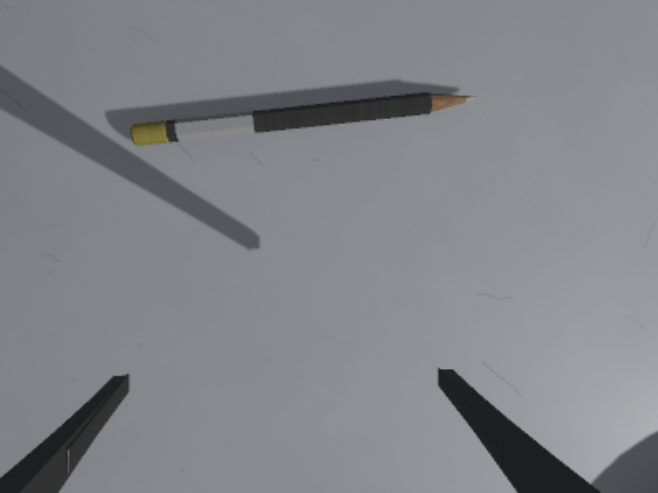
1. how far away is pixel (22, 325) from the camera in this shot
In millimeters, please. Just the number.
188
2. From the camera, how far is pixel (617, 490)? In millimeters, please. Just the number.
224
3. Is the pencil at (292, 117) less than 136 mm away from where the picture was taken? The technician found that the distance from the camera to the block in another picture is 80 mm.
No
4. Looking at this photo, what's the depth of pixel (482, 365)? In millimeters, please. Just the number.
211
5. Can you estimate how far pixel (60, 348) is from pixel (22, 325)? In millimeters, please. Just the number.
18
